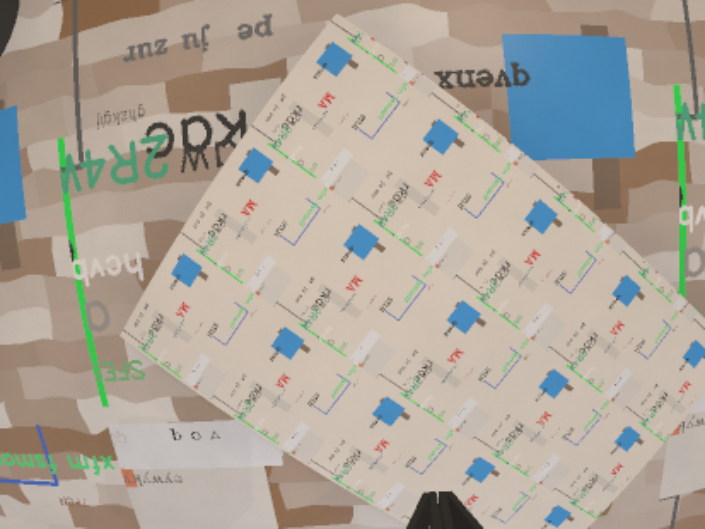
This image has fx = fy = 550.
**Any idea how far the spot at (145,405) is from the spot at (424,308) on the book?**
0.147 metres

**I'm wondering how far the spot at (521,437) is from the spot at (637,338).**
0.07 metres

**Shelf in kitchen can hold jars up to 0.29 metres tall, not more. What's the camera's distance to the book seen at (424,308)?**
0.22 metres

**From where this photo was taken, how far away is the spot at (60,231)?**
0.241 metres

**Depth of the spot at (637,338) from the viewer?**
0.219 metres

